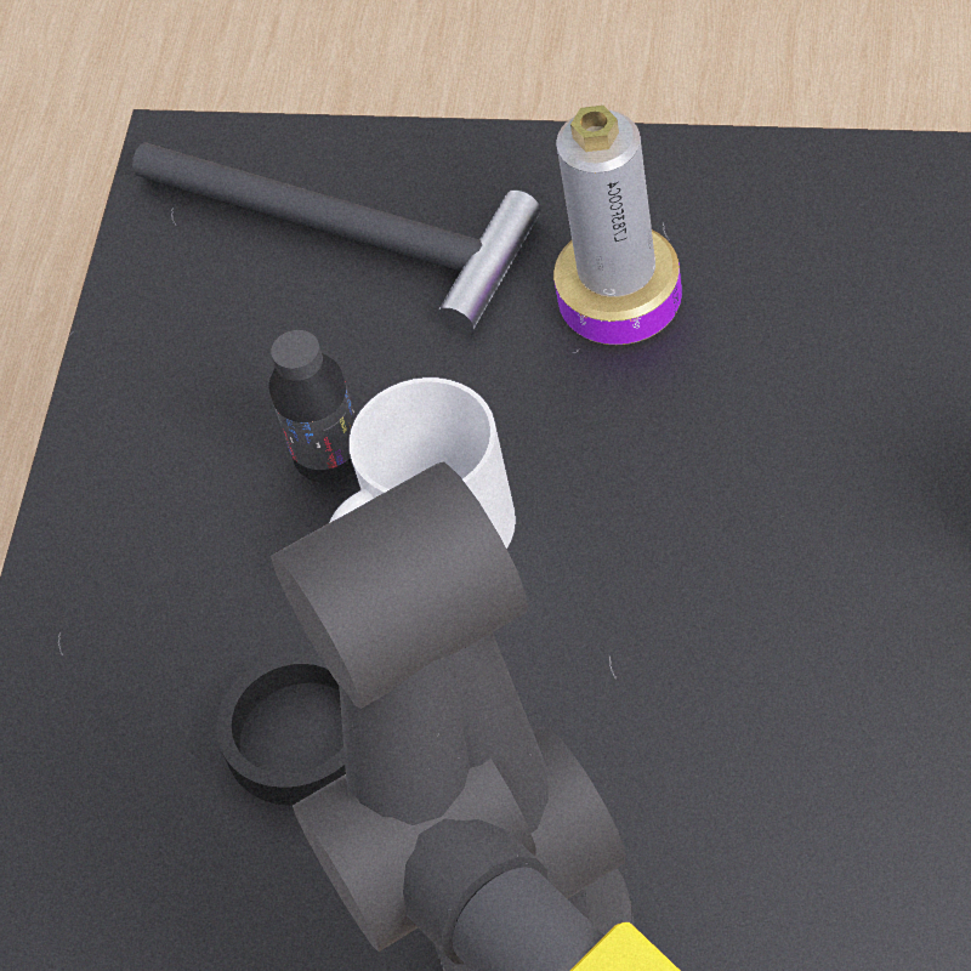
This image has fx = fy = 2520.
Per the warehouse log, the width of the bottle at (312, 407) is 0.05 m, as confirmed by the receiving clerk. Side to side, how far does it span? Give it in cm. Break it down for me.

True span: about 5.0 cm (as stated)
No estimate is needed, so the answer is 5.0 cm.
